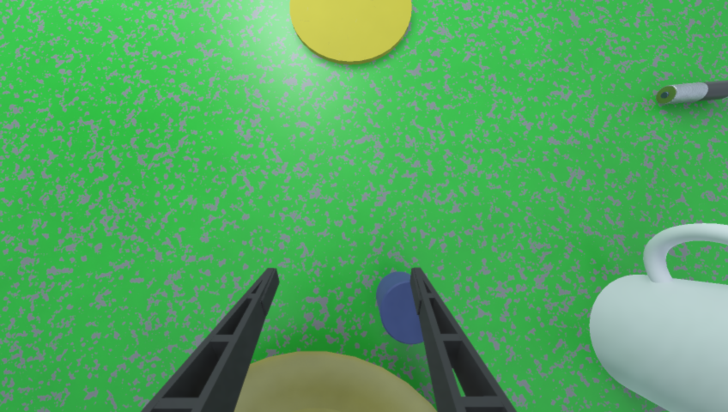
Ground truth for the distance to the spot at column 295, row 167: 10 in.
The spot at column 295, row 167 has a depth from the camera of 10 in.
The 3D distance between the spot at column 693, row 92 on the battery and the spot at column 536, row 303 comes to 10 in.
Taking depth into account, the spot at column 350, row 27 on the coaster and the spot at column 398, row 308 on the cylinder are 11 in apart.
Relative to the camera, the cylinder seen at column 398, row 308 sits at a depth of 7 in.
